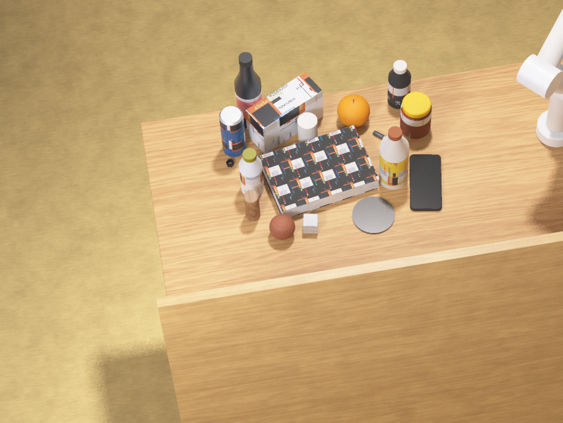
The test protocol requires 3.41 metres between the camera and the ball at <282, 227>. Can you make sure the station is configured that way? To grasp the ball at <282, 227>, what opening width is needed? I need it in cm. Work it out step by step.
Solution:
Distance ≈ 356.3 cm
Endpoints: (269, 226), (294, 226)
Size in the image = 294 − 269 = 25 px
Focal length ≈ 1650 px
True size = distance × size in the image ÷ focal length = 356.3 × 25 ÷ 1650 = 5.4 cm
